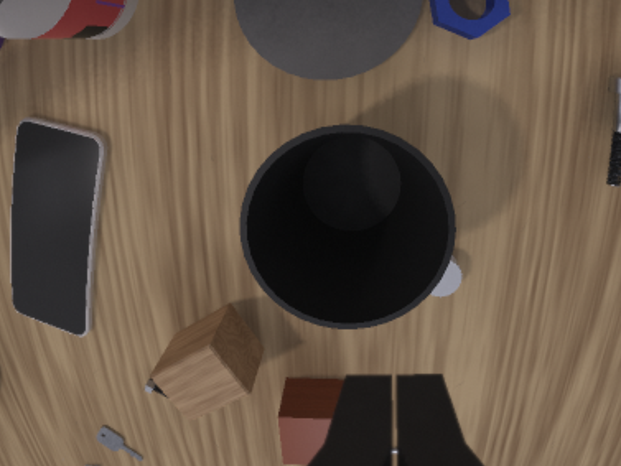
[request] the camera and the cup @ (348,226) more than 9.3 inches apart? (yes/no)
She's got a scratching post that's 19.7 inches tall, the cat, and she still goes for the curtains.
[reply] Yes
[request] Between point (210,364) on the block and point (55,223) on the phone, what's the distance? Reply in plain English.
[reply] Around 5.7 inches, point to point.
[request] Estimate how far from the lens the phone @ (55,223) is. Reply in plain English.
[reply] That's 11.8 inches.
